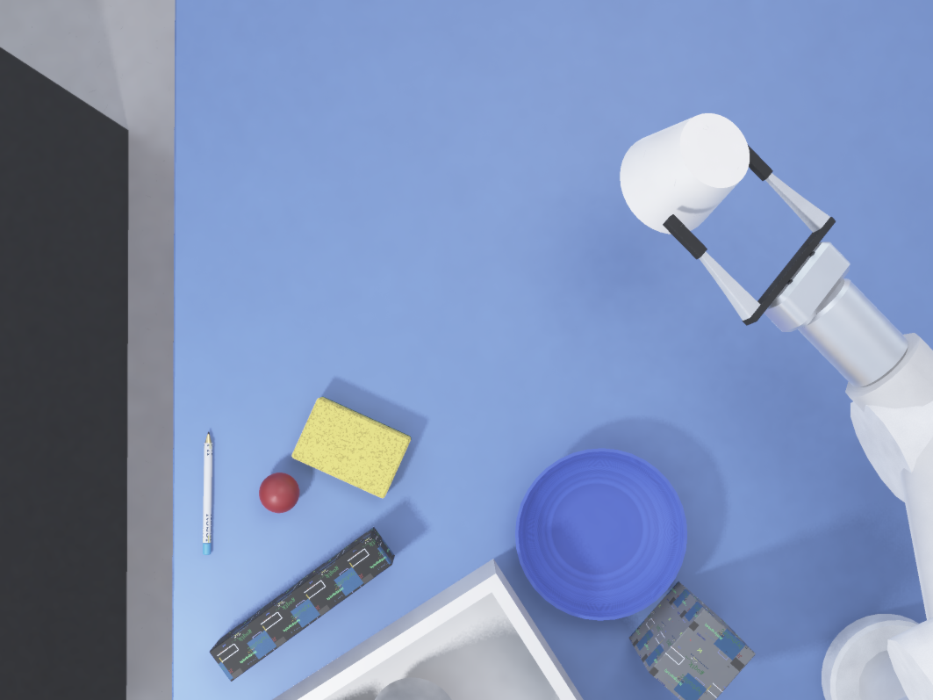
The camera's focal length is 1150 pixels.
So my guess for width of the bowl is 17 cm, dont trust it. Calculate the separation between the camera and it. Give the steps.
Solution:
Real size ≈ 16.7 cm
Edges: (540, 594), (661, 474)
Size in pixels = √((661 − 540)² + (594 − 474)²) = 170 px
Distance = focal length × real size ÷ size in pixels = 1150 × 16.7 ÷ 170 = 113.0 cm
